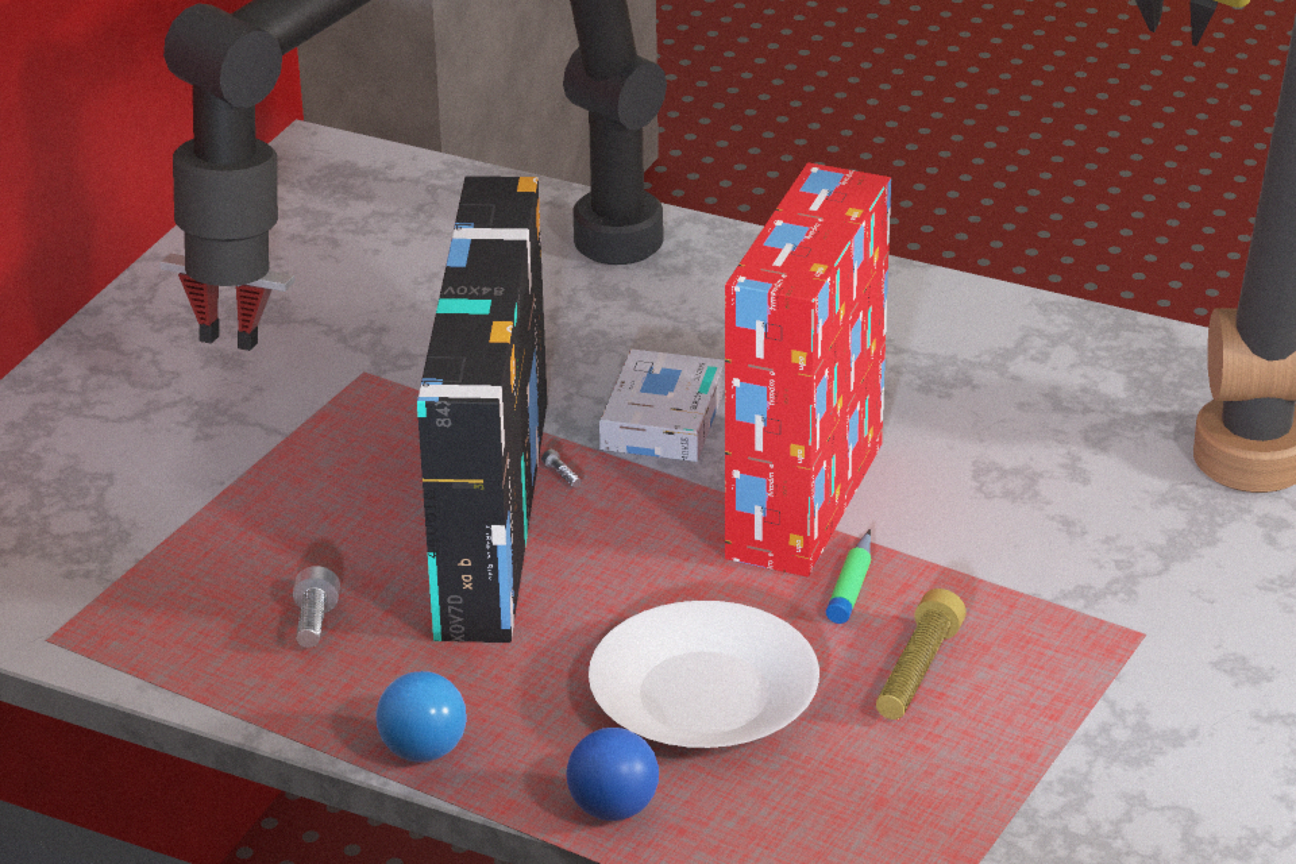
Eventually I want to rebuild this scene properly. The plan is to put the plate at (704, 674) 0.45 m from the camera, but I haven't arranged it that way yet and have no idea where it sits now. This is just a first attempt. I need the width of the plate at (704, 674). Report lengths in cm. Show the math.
Distance ≈ 198.8 cm
Edges: (589, 674), (818, 674)
Span in the image = 818 - 589 = 229 px
Focal length ≈ 3090 px
Actual span = distance × span in the image / focal length = 198.8 × 229 / 3090 = 14.7 cm
